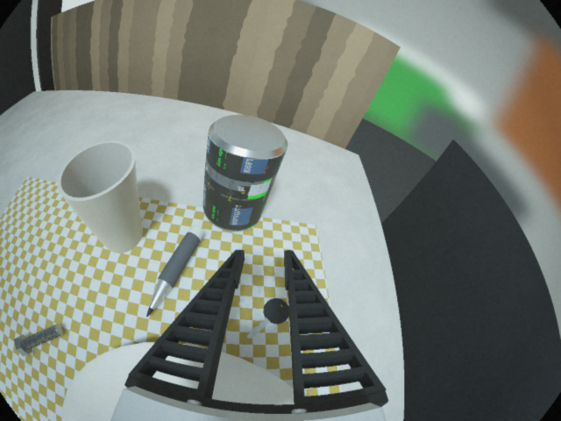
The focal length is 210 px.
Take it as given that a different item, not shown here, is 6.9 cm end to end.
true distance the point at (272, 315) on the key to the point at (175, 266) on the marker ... 10.1 cm.
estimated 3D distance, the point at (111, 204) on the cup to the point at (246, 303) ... 14.7 cm.
